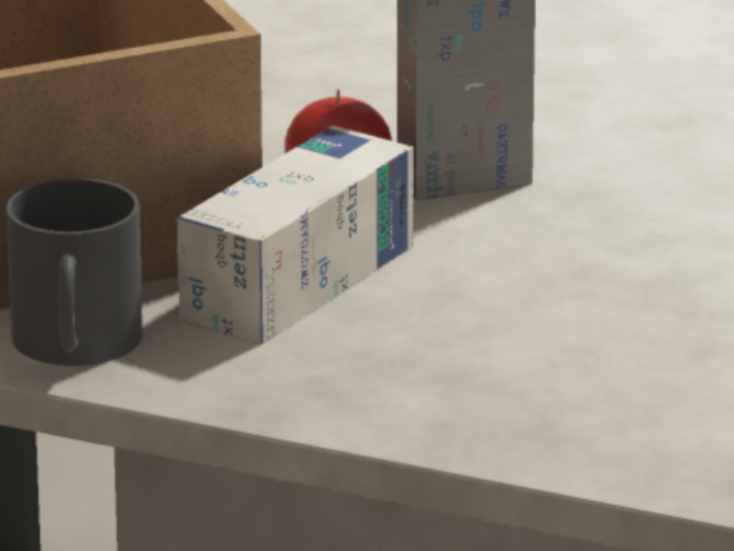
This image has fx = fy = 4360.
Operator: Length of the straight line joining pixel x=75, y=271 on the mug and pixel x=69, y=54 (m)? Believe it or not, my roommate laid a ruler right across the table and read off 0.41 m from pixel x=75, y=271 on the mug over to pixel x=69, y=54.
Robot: 0.41
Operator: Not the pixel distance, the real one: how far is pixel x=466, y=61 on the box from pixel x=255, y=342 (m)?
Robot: 0.3
